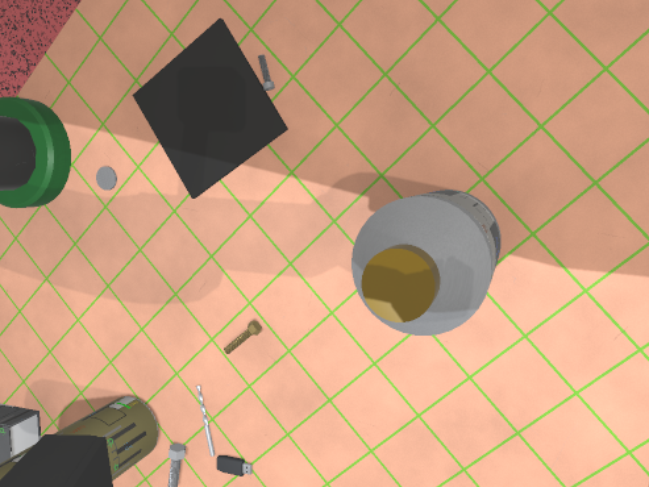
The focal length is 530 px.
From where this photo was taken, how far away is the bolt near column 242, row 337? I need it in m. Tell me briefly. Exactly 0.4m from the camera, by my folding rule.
Depth: 0.4m.
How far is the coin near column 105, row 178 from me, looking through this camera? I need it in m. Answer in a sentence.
The camera is 0.432m from the coin near column 105, row 178.
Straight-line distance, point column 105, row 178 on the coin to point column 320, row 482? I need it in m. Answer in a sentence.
It comes to 0.289m.
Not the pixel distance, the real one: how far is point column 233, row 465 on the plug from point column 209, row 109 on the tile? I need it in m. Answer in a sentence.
It comes to 0.272m.
